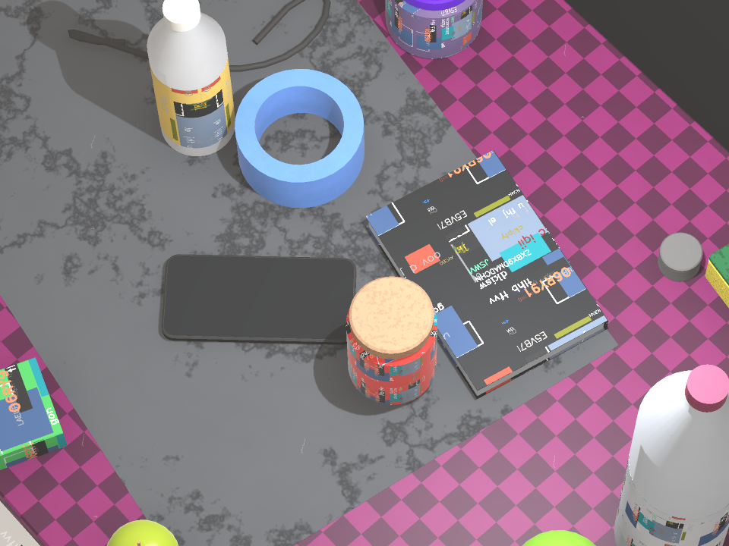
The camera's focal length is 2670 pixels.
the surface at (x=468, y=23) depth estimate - 2.31m
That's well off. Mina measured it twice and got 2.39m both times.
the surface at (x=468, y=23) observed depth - 2.39m
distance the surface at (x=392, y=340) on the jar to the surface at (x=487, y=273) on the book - 0.16m
